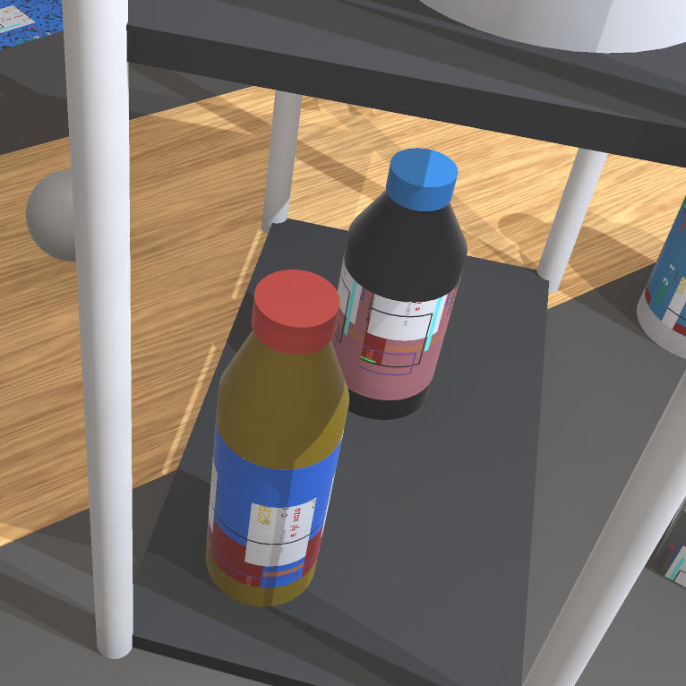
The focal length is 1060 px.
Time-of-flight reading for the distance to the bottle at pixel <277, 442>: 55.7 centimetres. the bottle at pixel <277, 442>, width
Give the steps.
Distance ≈ 55.7 cm, as given
Endpoints: (215, 426), (338, 449)
Size in the image = √((338 - 215)² + (449 - 426)²) = 125 px
True size = distance × size in the image / focal length = 55.7 × 125 / 1060 = 6.6 cm
